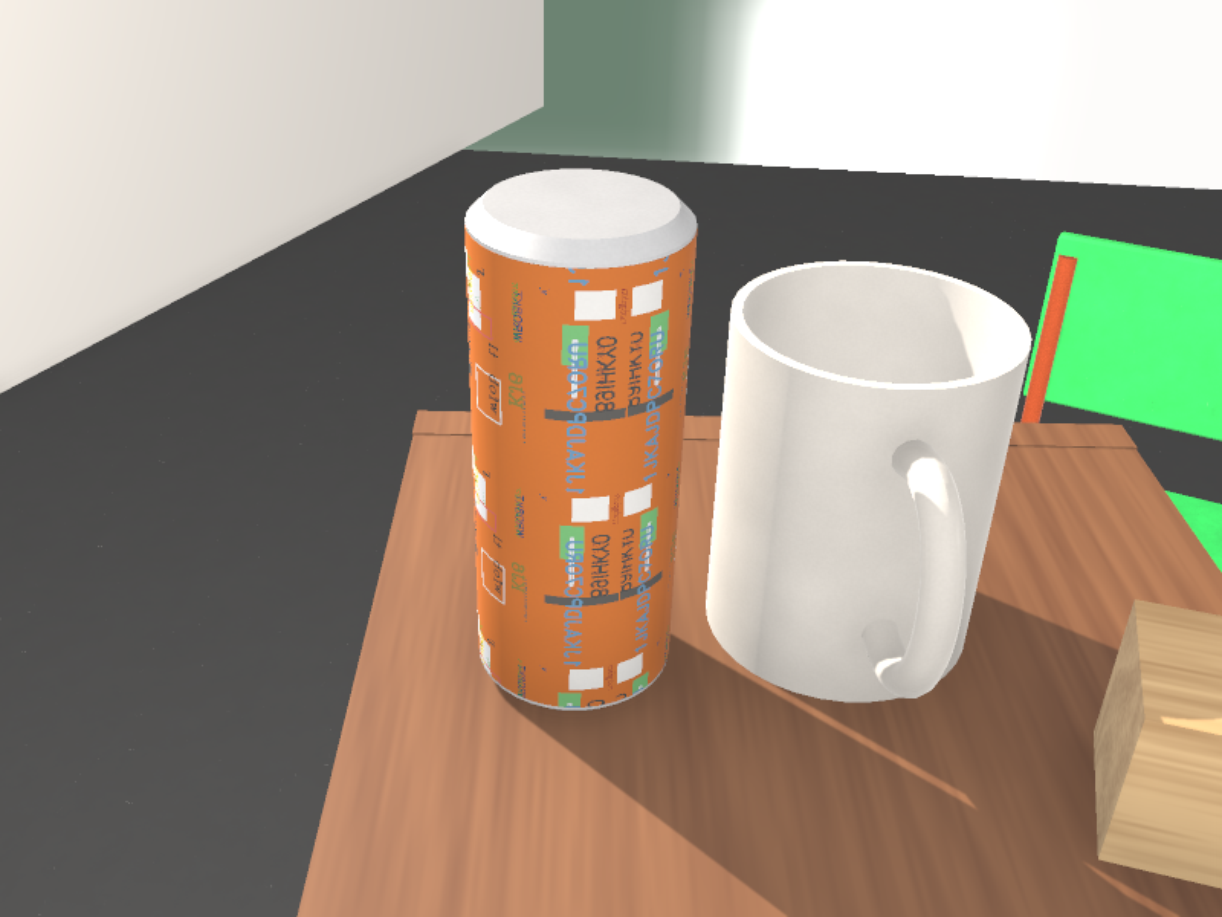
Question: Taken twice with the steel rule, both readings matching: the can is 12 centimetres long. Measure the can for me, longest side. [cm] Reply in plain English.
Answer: 12 centimetres.

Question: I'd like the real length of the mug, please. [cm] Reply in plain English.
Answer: It's 10.6 centimetres long.

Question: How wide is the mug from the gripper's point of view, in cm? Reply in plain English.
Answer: 6.3 centimetres wide.

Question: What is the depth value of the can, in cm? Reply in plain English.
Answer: 25.2 centimetres.

